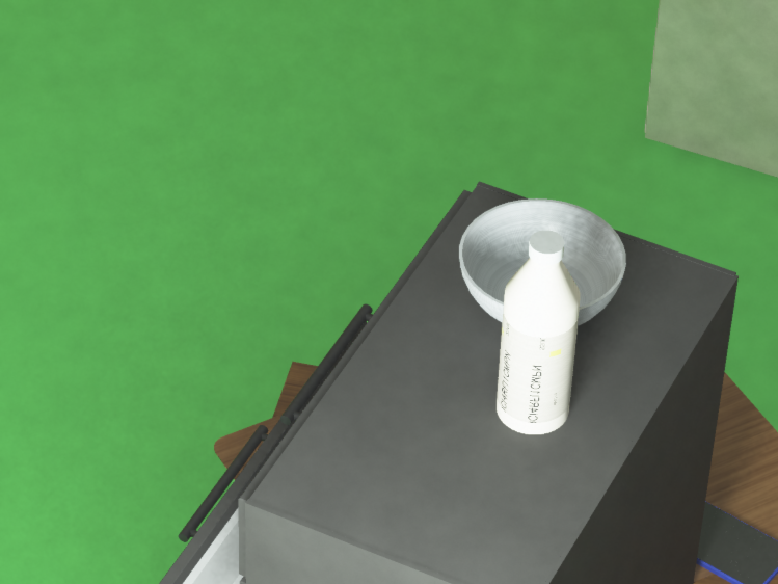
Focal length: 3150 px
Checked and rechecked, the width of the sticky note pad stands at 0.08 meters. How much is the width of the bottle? 0.06 meters.
